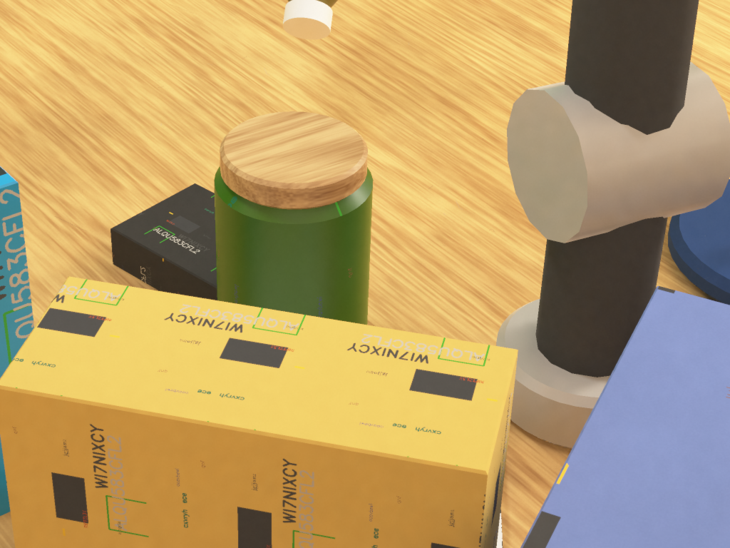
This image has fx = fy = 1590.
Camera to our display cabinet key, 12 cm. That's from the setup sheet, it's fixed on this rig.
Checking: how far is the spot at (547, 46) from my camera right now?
116.9 cm
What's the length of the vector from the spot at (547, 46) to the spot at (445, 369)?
71.4 cm
